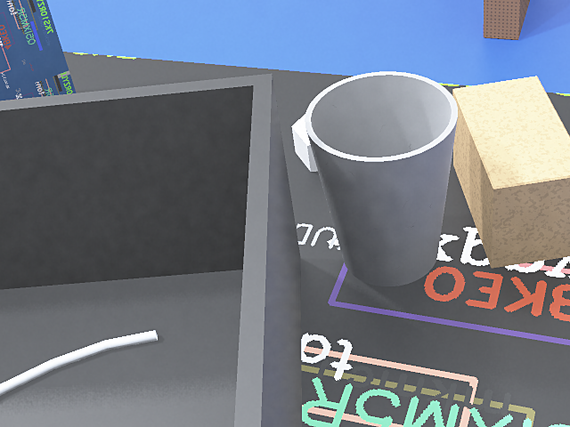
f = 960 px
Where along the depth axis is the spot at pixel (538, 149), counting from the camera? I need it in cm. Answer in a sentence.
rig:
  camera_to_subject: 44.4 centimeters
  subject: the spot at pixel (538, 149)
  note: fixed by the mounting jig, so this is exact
That's 44.4 centimeters.
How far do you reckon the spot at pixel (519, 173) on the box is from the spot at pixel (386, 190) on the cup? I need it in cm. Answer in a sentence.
I get 6.7 centimeters.
